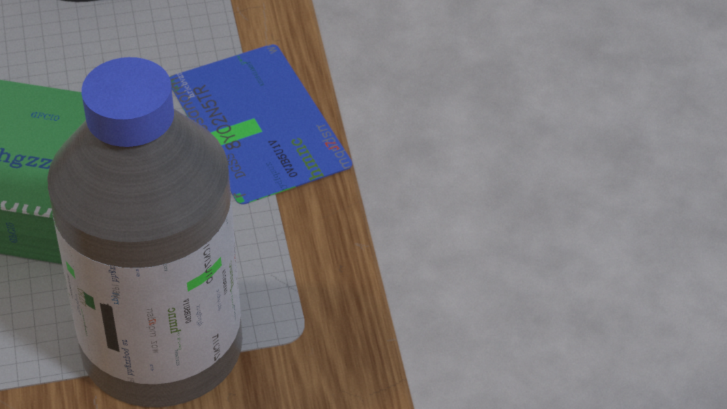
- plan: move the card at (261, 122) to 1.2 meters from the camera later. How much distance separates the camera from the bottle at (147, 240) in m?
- approx. 0.602 meters
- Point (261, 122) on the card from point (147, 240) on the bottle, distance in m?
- approx. 0.182 meters
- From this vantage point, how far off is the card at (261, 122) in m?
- approx. 0.775 meters
